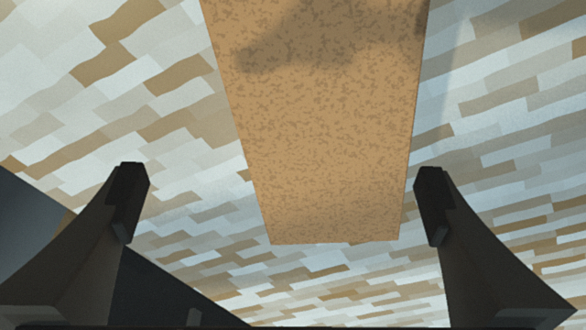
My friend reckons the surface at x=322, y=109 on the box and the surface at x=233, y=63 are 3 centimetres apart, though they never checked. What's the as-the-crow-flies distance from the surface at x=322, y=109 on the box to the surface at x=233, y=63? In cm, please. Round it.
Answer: 4 centimetres
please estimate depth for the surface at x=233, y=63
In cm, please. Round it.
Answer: 13 centimetres
